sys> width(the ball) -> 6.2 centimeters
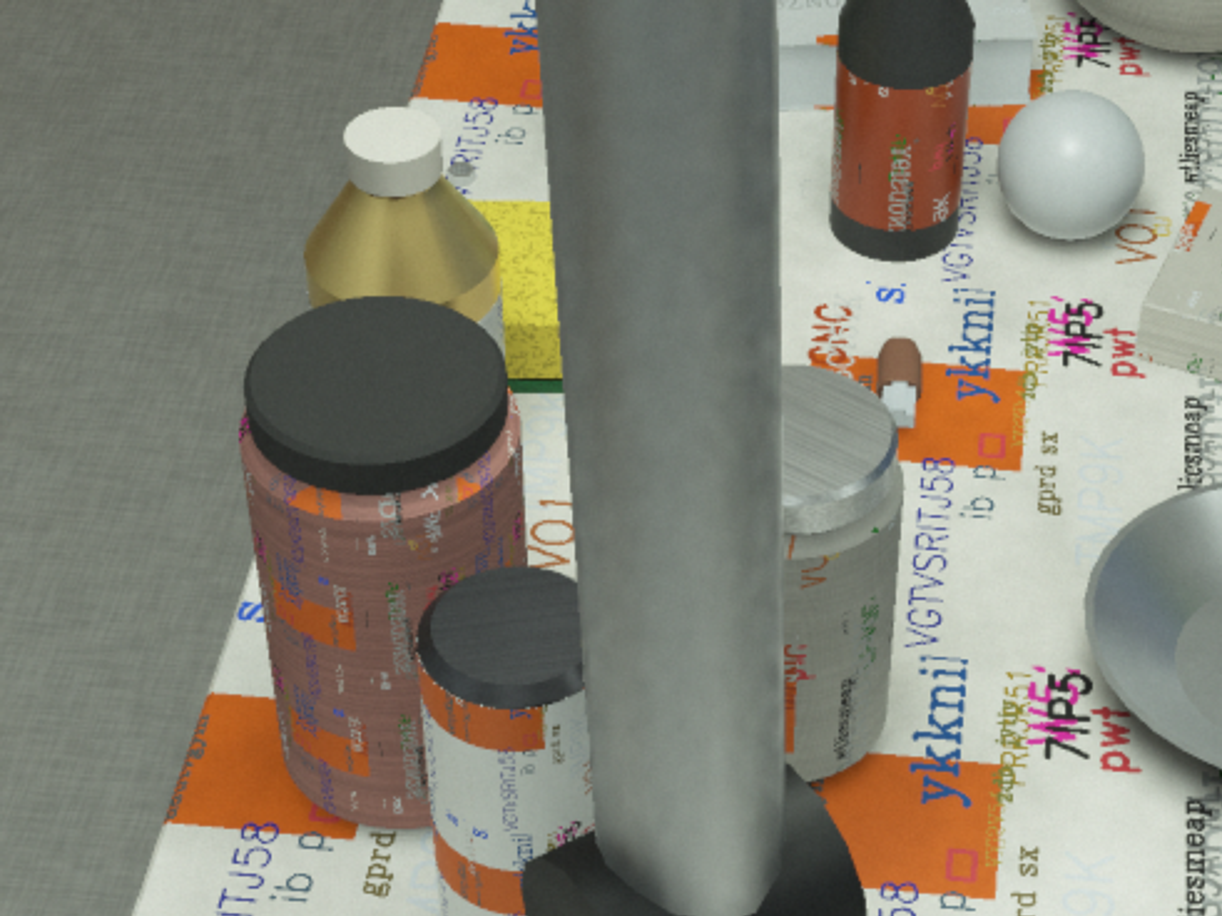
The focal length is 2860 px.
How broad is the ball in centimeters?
6.2 centimeters
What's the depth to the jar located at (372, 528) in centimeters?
~88.6 centimeters
